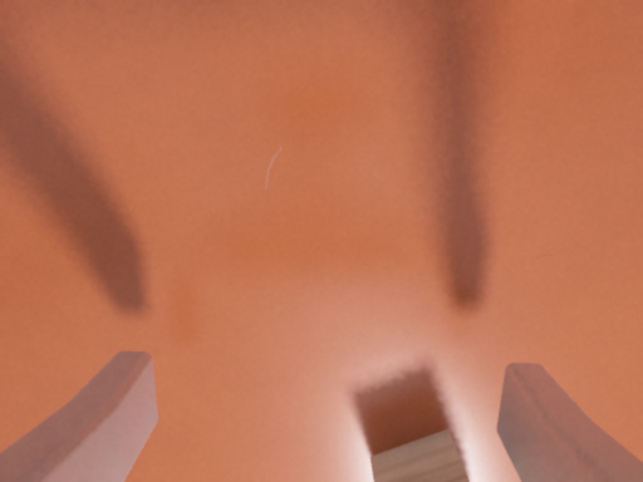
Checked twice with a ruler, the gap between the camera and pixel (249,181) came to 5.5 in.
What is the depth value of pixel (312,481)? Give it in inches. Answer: 6.6
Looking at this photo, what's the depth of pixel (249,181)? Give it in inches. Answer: 5.5
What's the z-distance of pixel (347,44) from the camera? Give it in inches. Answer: 5.1
